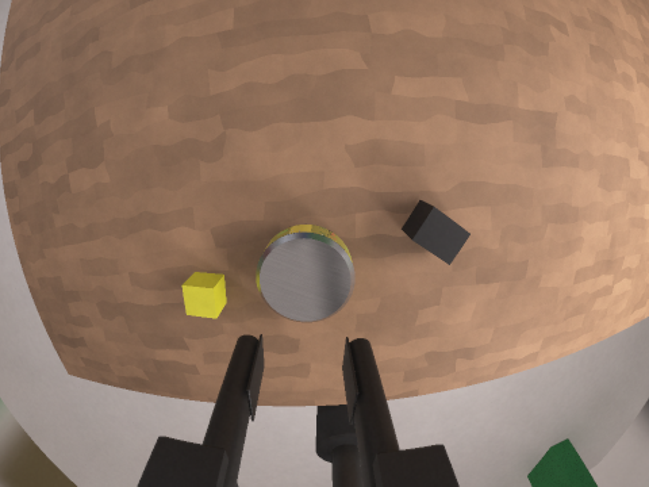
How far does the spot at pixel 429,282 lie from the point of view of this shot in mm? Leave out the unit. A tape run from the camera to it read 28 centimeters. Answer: 280
